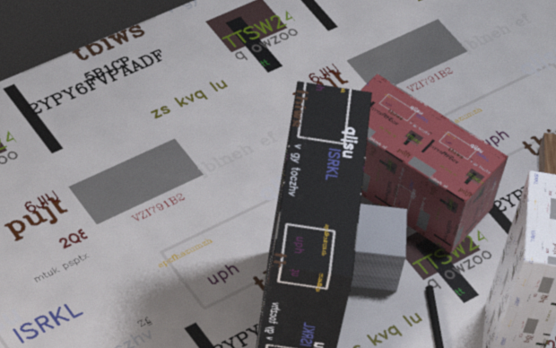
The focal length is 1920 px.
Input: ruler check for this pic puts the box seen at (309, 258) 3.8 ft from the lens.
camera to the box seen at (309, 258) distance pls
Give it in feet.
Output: 3.8 ft
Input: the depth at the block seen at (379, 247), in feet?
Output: 4.4 ft
